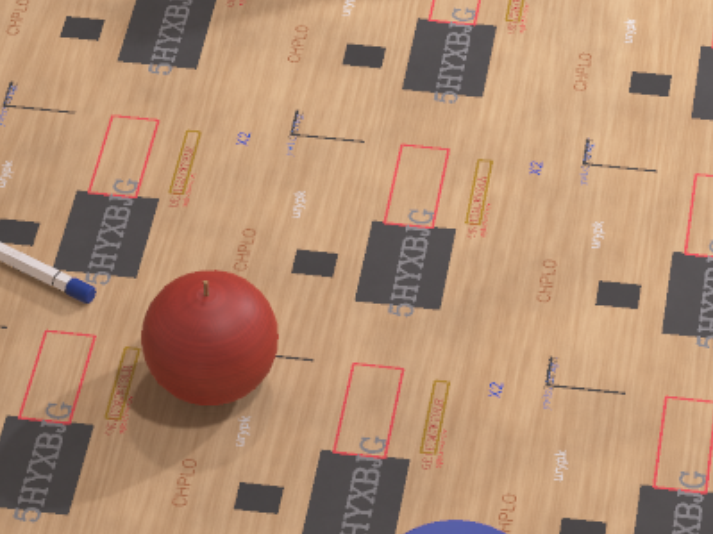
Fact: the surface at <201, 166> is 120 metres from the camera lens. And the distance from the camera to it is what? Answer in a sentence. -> 120 metres can't be right. It looks like about 1.99 metres.
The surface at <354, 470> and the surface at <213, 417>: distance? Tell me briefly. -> About 0.09 metres.
